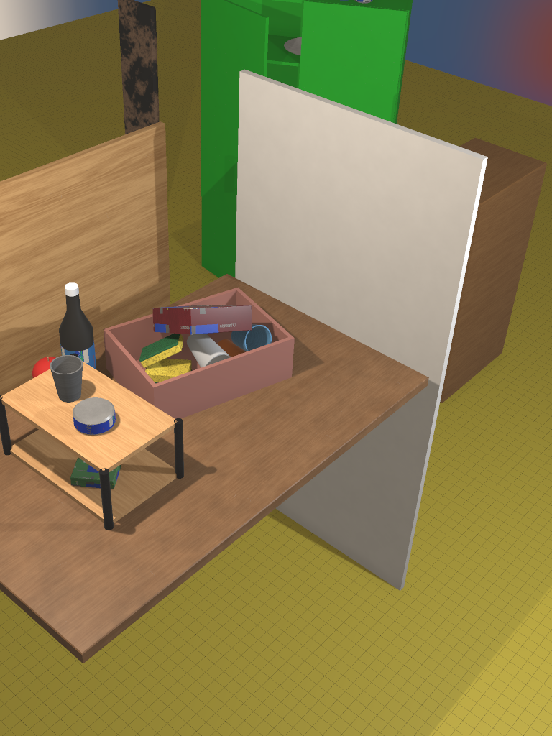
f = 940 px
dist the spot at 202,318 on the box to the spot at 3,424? 0.5 metres
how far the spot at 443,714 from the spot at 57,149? 3.89 metres
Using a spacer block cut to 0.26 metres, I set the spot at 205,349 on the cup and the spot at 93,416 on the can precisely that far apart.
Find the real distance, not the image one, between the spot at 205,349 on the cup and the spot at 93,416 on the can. 0.26 metres
